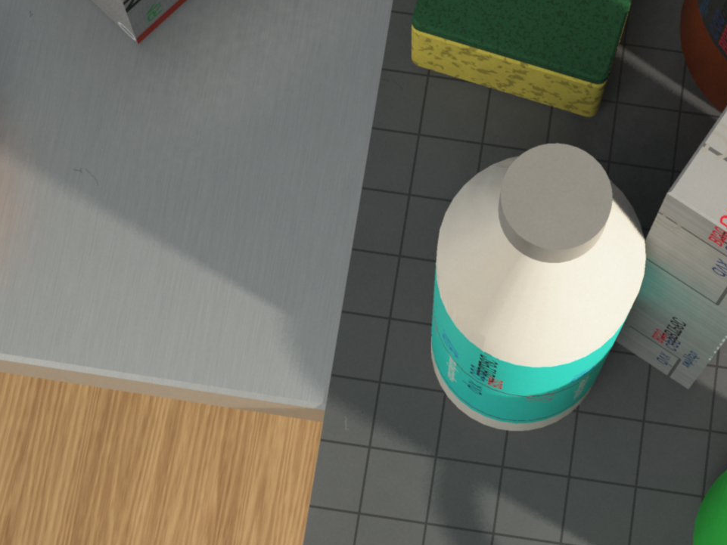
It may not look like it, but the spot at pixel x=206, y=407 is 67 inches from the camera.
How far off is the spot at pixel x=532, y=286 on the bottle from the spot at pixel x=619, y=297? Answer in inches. 1.5 inches
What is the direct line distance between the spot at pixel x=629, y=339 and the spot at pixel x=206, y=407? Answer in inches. 38.5 inches
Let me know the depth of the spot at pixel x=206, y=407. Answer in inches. 67 inches
